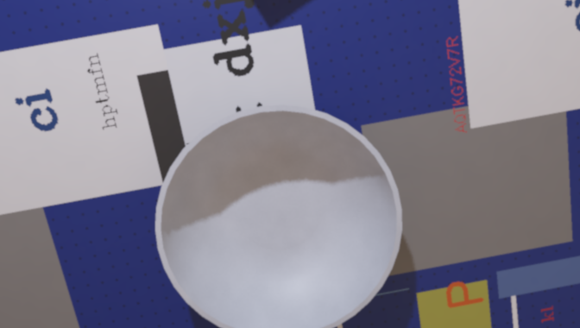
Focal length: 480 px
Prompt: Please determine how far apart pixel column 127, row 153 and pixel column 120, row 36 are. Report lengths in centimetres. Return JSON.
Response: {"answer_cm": 6.8}

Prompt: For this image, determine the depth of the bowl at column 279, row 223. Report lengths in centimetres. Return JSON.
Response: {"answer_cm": 30.1}

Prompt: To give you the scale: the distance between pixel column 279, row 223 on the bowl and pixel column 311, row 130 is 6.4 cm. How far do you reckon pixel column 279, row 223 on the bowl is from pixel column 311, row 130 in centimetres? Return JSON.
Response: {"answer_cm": 6.4}

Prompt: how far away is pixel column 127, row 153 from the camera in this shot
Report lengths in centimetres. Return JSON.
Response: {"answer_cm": 29.2}

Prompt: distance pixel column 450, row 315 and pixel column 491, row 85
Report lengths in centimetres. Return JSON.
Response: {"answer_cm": 15.4}

